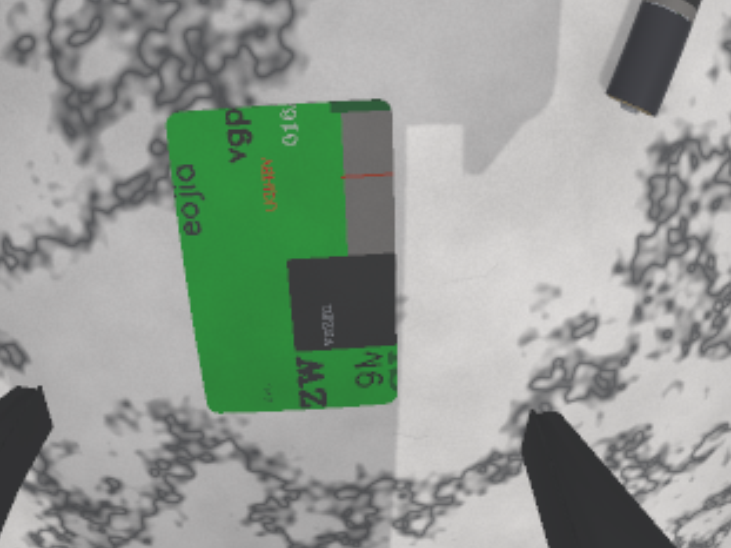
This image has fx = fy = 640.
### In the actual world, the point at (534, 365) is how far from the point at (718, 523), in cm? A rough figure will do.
14

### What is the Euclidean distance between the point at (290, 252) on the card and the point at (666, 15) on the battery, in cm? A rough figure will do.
11

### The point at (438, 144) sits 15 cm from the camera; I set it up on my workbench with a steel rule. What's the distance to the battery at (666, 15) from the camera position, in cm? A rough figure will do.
13

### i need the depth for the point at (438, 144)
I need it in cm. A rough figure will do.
15

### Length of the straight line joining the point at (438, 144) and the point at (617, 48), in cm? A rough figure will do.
5

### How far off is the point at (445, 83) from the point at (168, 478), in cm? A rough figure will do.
14

